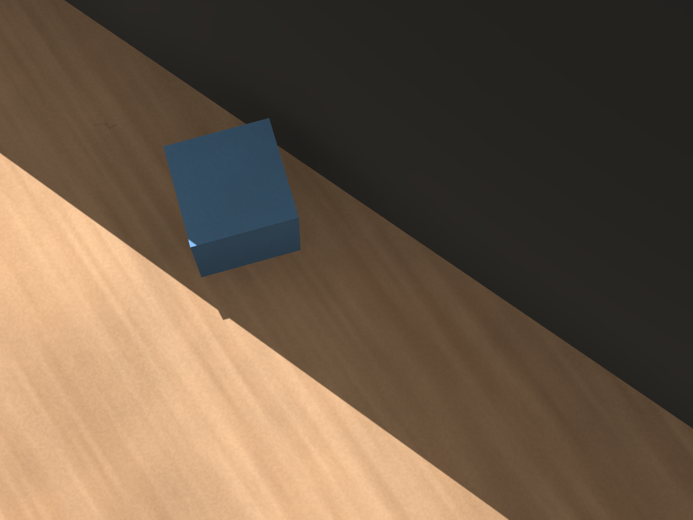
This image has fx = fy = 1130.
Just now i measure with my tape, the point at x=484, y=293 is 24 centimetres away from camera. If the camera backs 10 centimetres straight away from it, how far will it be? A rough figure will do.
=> 34 centimetres
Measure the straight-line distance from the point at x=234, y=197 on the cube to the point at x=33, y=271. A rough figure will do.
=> 5 centimetres
